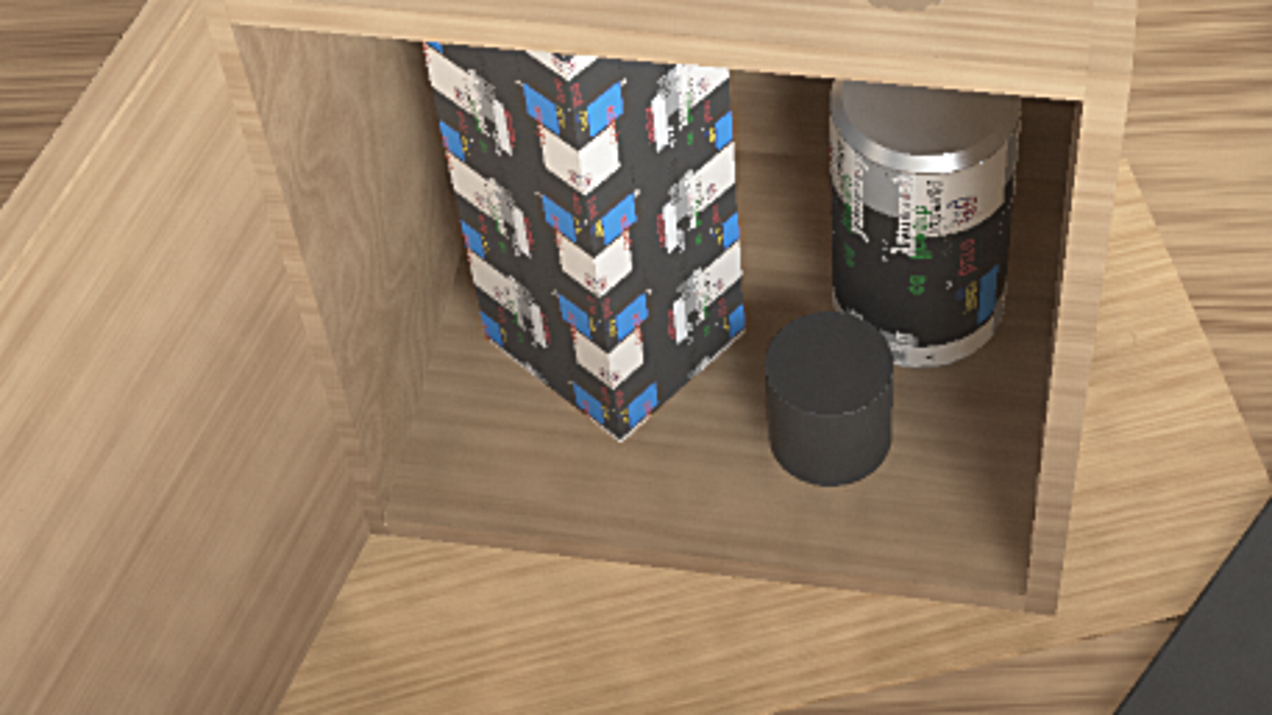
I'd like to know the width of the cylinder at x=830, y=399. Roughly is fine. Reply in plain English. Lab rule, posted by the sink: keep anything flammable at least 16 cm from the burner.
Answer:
The physical width of the cylinder at x=830, y=399 comes out to 4 cm.
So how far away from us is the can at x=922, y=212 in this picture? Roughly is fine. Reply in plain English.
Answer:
The can at x=922, y=212 sits 80 cm from the camera.
